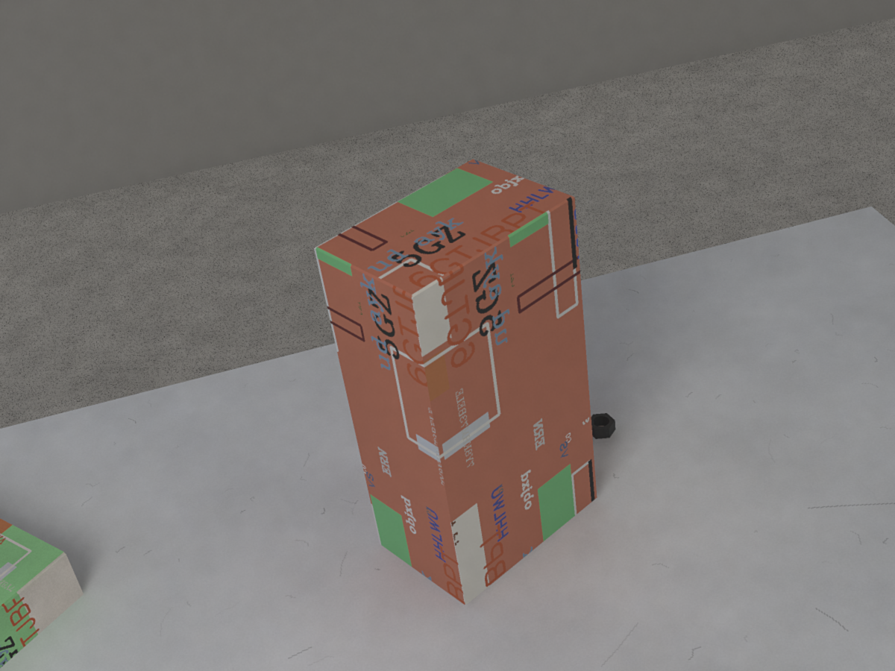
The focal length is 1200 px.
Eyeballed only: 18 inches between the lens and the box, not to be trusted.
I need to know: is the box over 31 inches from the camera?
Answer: nope
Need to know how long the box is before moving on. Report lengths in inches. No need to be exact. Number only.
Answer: 7
